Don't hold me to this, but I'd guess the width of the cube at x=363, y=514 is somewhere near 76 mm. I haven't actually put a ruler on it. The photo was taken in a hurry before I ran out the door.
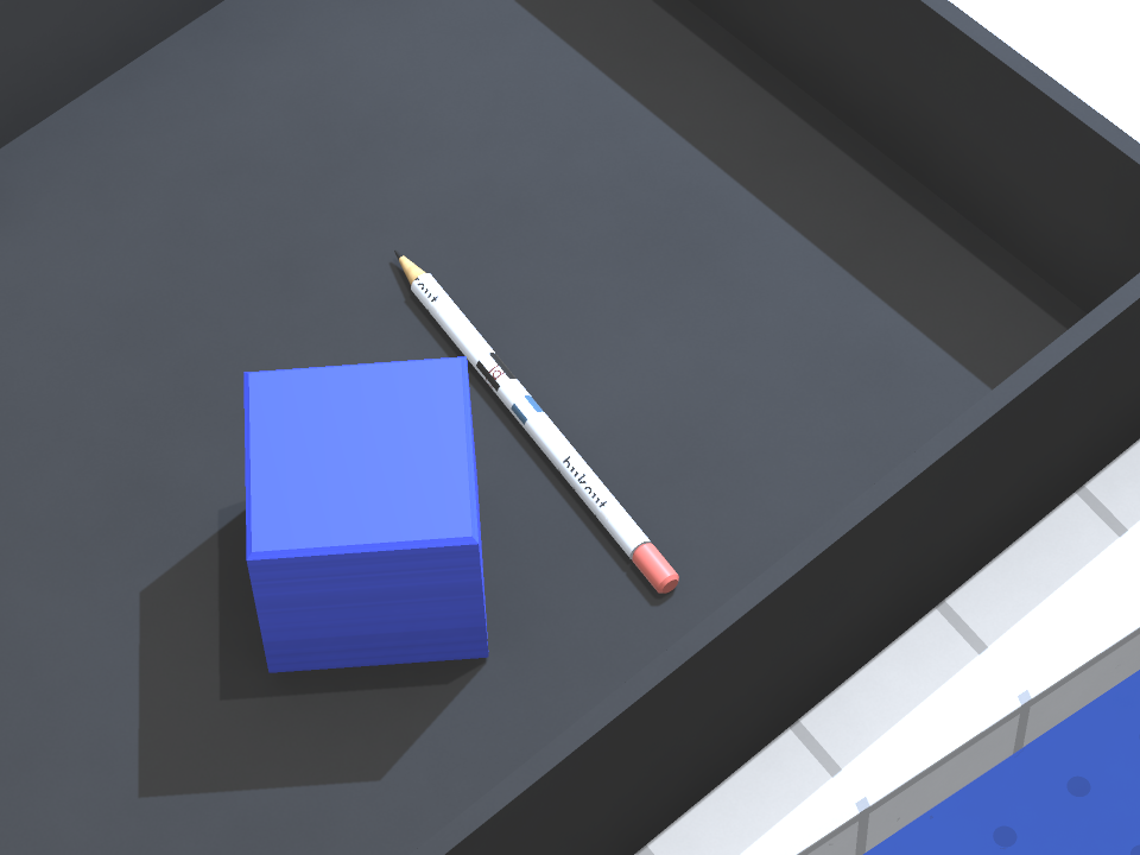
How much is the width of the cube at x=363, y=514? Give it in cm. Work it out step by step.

Distance from the camera ≈ 80.6 cm
Edge pixels: (245, 523), (478, 506)
Size in pixels = √((478 − 245)² + (523 − 506)²) = 234 px
Focal length ≈ 3250 px
True size = distance from the camera × size in pixels / focal length = 80.6 × 234 / 3250 = 5.8 cm
